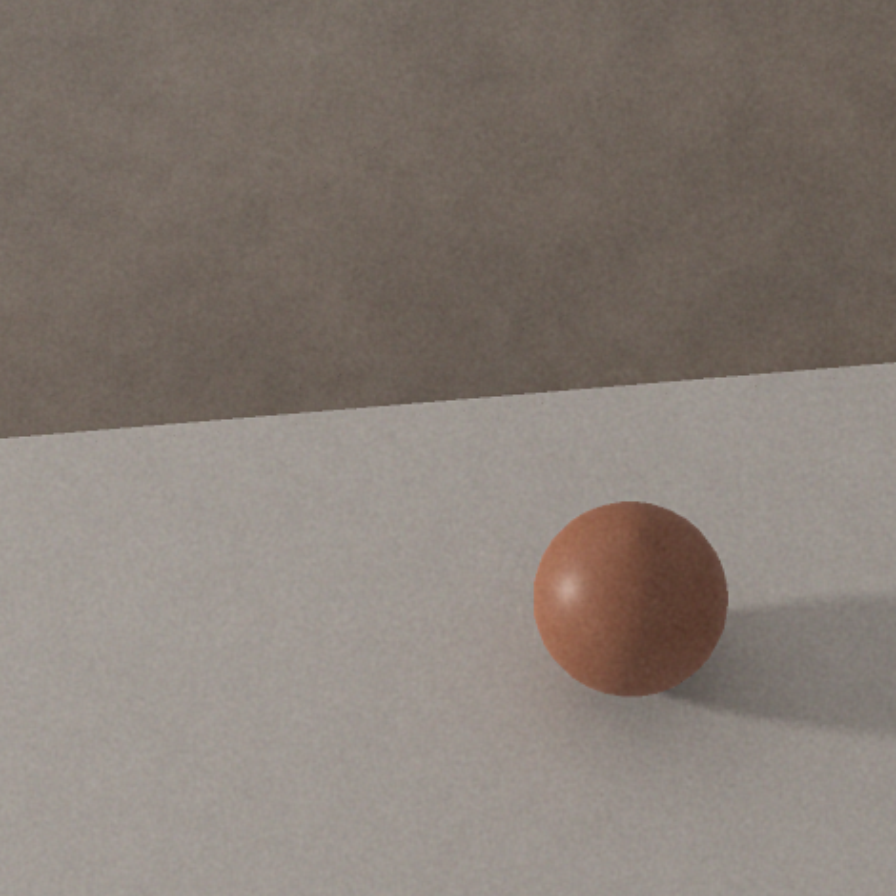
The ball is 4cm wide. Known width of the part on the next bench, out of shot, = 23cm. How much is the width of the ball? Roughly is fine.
4cm wide.
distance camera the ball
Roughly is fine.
43cm.
